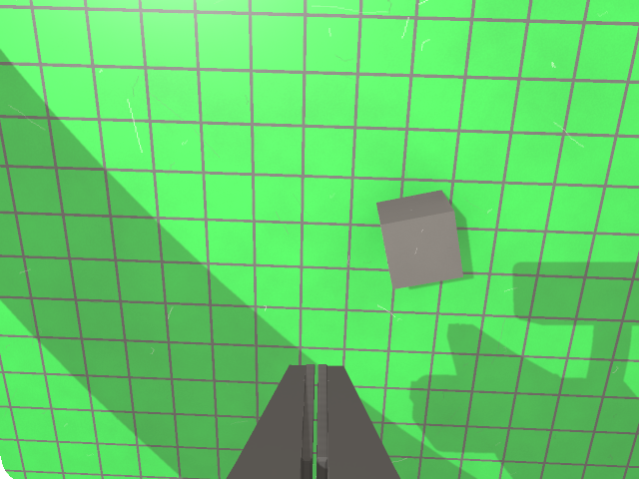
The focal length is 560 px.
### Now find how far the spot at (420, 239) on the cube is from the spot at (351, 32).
I get 103 millimetres.

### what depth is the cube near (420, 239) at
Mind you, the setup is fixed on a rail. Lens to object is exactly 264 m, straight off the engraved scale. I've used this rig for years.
264 m can't be right. It looks like about 264 millimetres.

